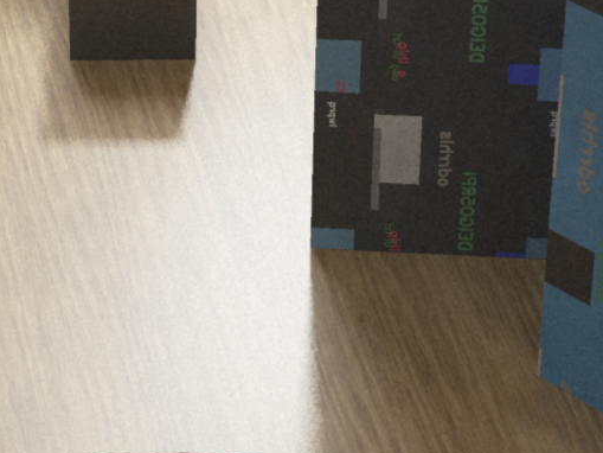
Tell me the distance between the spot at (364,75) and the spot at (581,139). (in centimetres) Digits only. 9.4
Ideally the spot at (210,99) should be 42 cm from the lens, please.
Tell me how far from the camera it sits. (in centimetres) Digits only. 99.1
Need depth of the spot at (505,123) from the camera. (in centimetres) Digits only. 88.5
